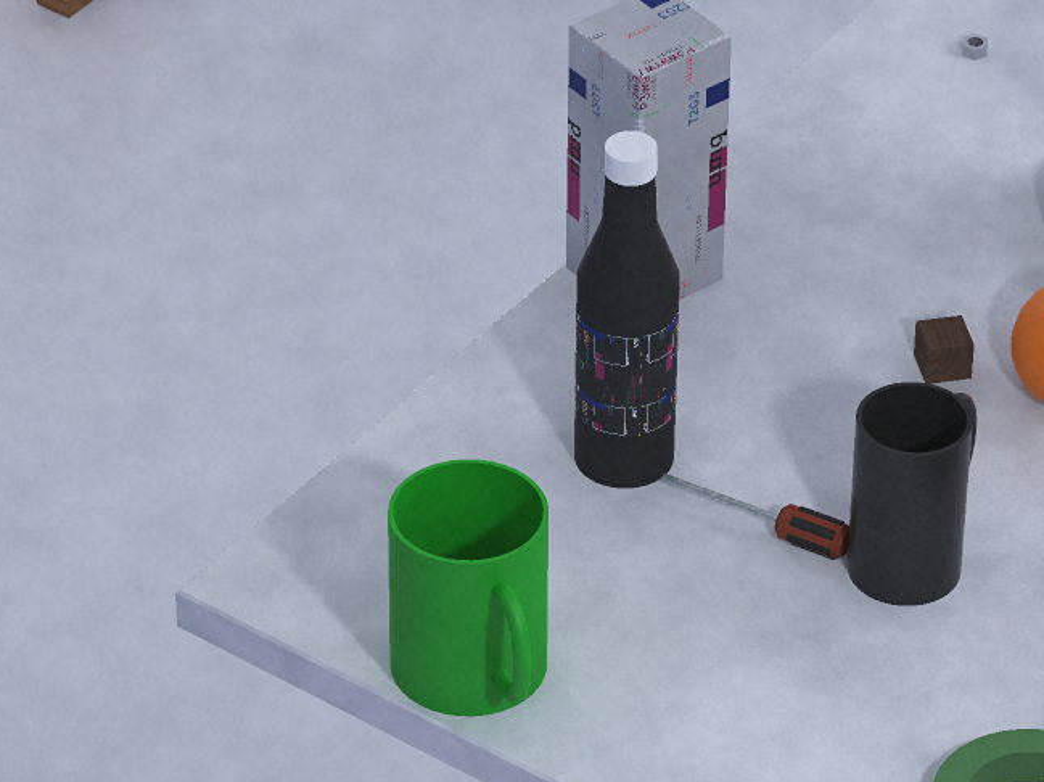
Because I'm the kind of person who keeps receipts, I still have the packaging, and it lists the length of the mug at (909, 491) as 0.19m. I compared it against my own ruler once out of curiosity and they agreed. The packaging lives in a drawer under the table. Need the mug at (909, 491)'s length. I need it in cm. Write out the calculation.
Physical span = 19.0 cm (as stated)
Answer: 19.0 cm
